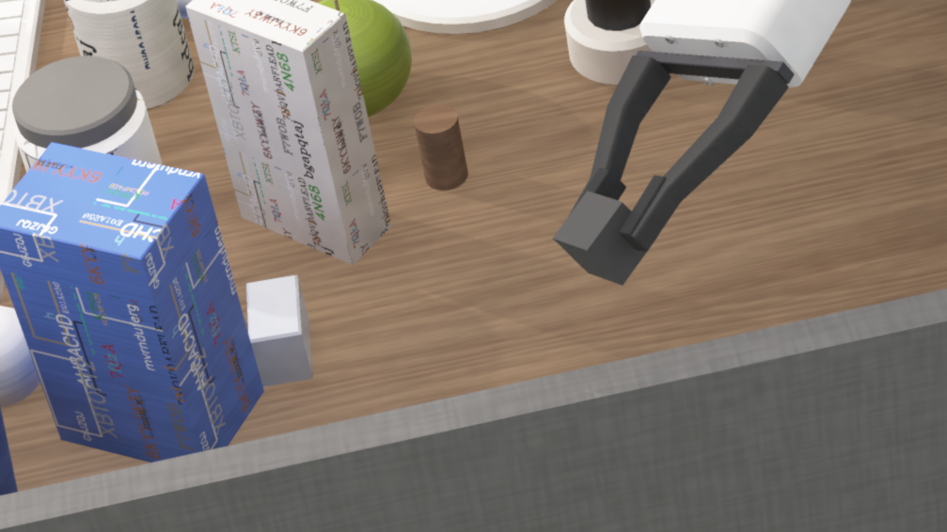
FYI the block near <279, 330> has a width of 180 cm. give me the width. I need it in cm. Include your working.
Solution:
180 cm can't be right, so I'll go by the picture.
Depth ≈ 146.4 cm
Edges: (249, 335), (309, 326)
Span in the image = sqrt((309 - 249)^2 + (335 - 326)^2) = 61 px
Focal length ≈ 2650 px
Physical span = depth * span in the image / focal length = 146.4 * 61 / 2650 = 3.4 cm
